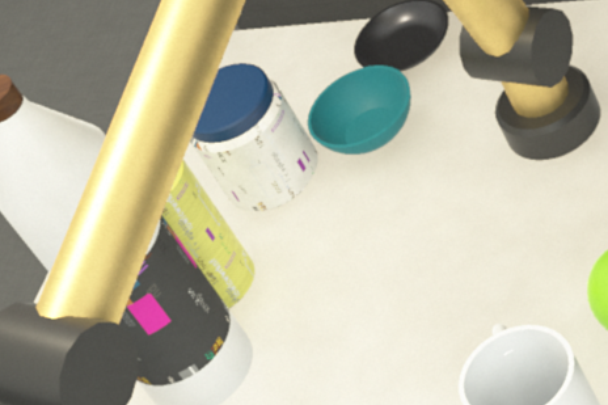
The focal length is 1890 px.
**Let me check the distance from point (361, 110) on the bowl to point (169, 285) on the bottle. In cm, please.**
They're about 29.7 centimeters apart.

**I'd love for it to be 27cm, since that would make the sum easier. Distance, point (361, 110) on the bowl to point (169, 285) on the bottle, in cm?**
It's about 29.7 centimeters.

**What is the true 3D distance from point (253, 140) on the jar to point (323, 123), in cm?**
Around 9.2 centimeters.

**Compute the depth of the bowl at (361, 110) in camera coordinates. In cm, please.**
Roughly 157 centimeters.

